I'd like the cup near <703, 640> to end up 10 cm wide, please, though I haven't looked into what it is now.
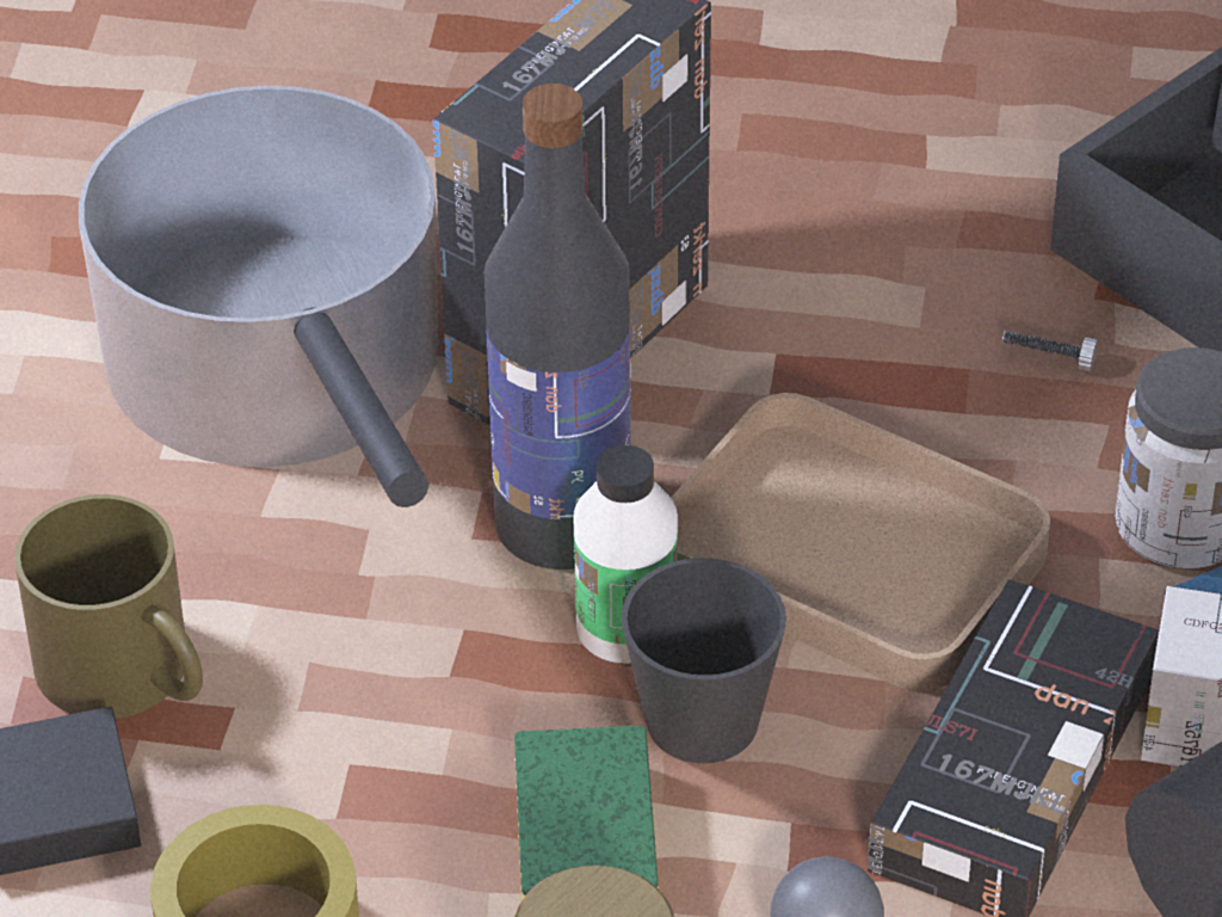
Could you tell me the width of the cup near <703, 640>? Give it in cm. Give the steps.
Distance from the camera ≈ 196.9 cm
Edges: (625, 638), (771, 679)
Size in the image = √((771 - 625)² + (679 - 638)²) = 152 px
Focal length ≈ 3850 px
Real size = distance from the camera · size in the image / focal length = 196.9 · 152 / 3850 = 7.8 cm
